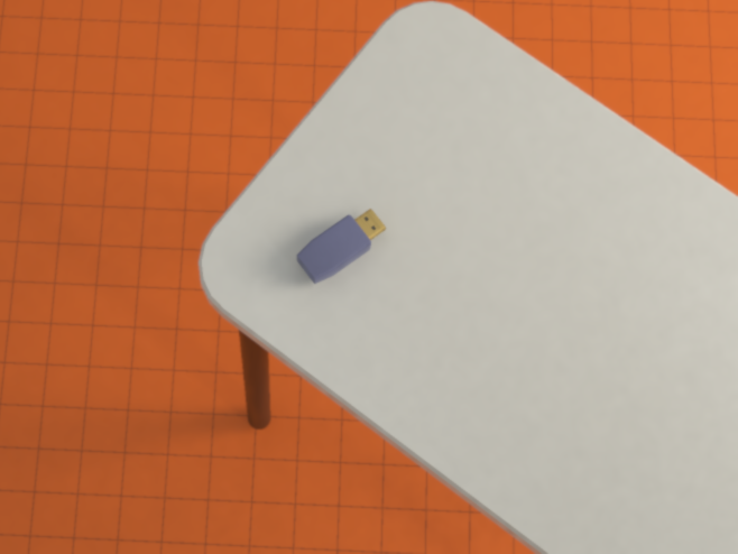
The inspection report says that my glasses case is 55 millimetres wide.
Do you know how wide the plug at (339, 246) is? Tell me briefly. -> I'd say 12 millimetres.
